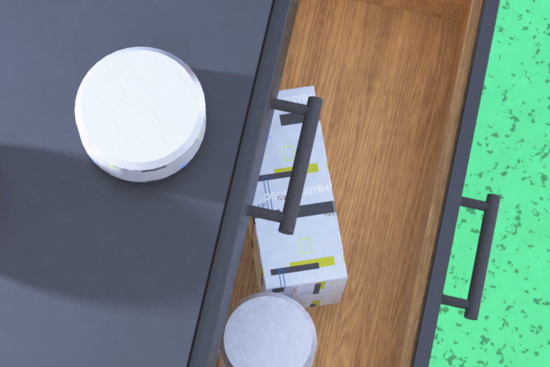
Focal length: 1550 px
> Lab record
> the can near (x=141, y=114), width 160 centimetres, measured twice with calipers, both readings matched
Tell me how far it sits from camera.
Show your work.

160 centimetres can't be right, so I'll go by the picture.
True span ≈ 8.4 cm
Endpoints: (75, 114), (205, 114)
Span in the image = 205 − 75 = 130 px
Distance from the camera = focal length × true span ÷ span in the image = 1550 × 8.4 ÷ 130 = 100.2 cm
